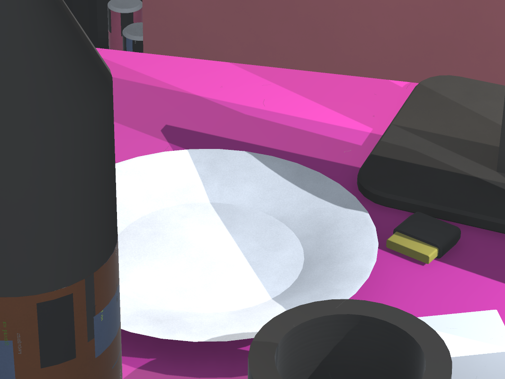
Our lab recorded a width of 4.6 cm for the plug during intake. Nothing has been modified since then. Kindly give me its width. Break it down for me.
True size ≈ 4.6 cm (as stated)
No estimate is needed, so the answer is 4.6 cm.
